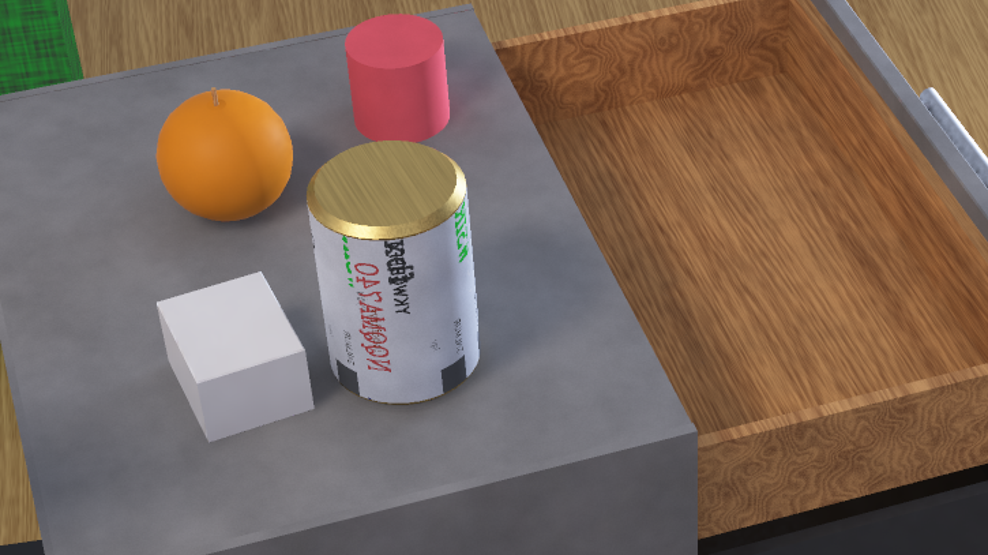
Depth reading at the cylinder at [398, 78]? 123 cm
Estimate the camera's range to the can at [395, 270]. 104.1 cm
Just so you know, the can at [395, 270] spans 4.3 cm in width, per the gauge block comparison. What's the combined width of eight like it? 34.4 cm
